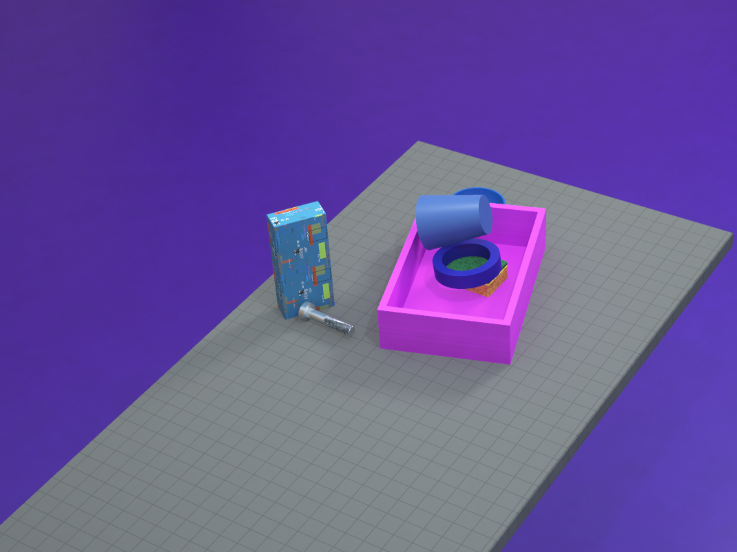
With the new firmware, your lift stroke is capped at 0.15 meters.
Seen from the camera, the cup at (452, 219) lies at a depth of 2.49 meters.
